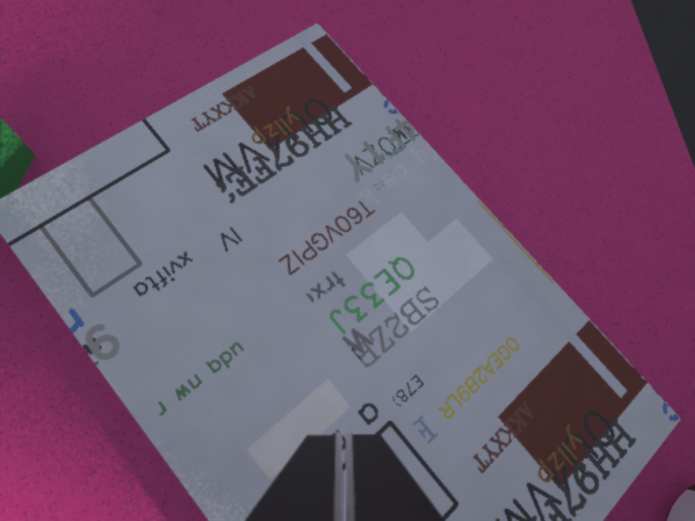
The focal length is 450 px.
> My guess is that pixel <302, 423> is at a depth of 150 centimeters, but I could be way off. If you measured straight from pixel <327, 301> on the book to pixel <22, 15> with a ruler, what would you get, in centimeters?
18.7 centimeters.
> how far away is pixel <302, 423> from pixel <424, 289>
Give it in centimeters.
6.4 centimeters.
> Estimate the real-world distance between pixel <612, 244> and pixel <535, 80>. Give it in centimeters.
9.2 centimeters.
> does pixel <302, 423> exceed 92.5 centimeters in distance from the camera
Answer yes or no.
No.
